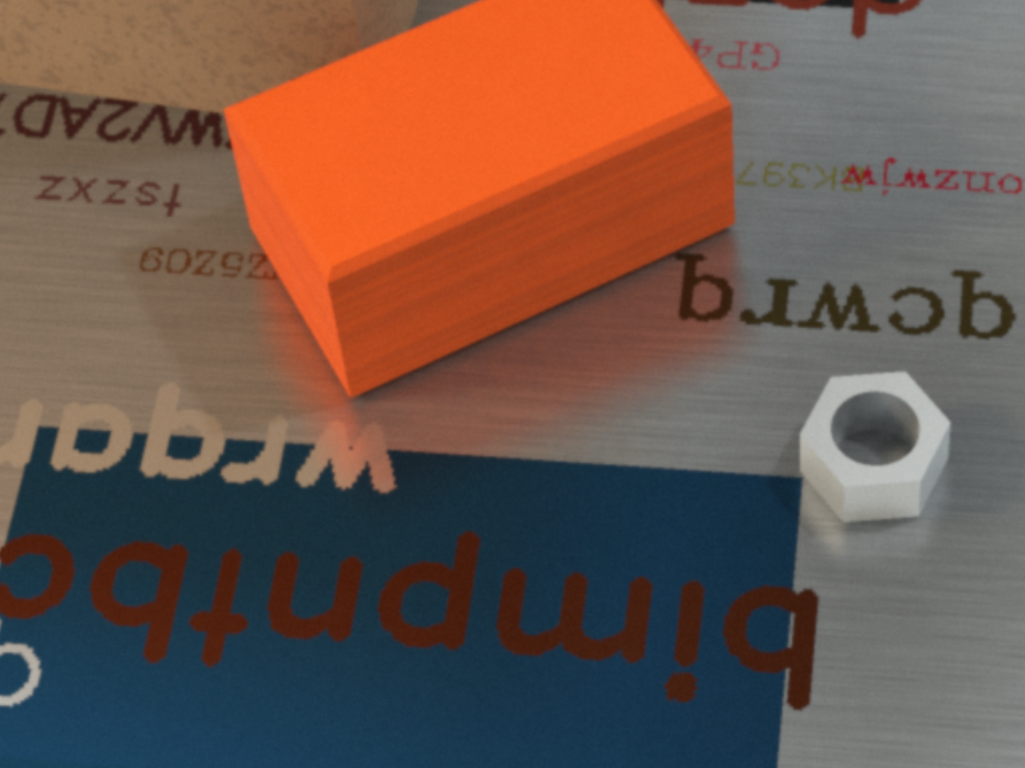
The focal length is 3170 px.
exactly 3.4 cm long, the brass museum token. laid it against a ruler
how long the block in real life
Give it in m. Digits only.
0.061
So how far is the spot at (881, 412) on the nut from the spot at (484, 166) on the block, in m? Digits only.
0.058
